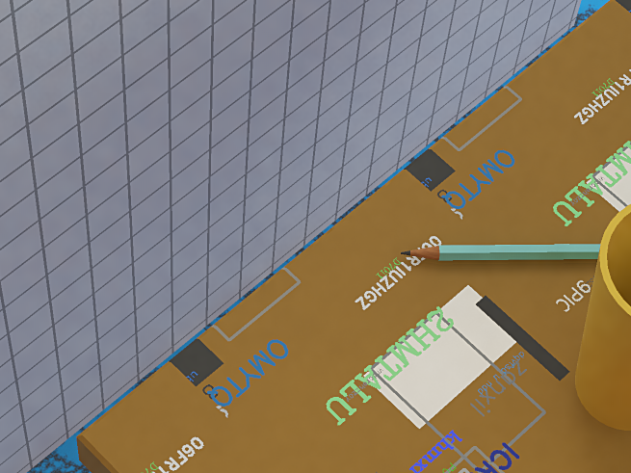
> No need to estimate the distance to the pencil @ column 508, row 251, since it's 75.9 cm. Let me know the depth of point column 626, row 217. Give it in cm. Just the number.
66.8
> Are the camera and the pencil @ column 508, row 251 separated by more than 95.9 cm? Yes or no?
no
